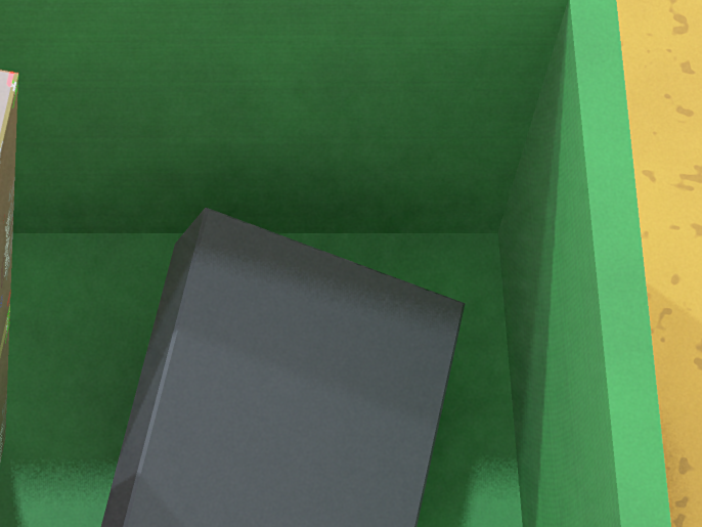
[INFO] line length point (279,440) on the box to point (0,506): 81 mm
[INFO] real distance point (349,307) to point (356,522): 55 mm
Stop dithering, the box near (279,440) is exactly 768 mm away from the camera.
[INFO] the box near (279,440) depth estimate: 768 mm
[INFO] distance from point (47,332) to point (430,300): 96 mm
